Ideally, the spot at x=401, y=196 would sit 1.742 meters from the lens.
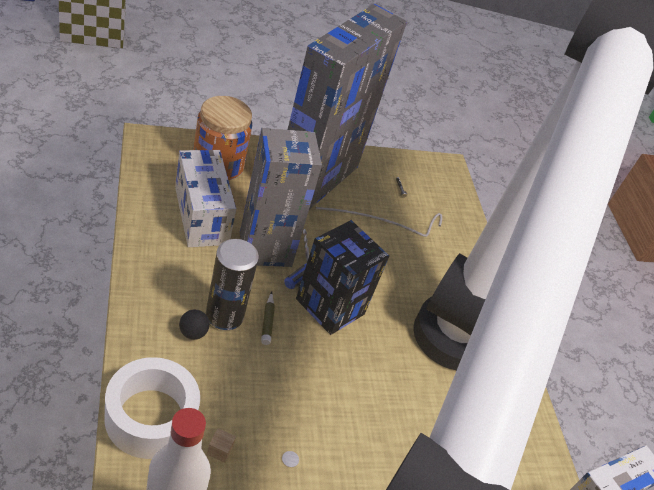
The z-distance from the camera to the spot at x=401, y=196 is 1.316 meters.
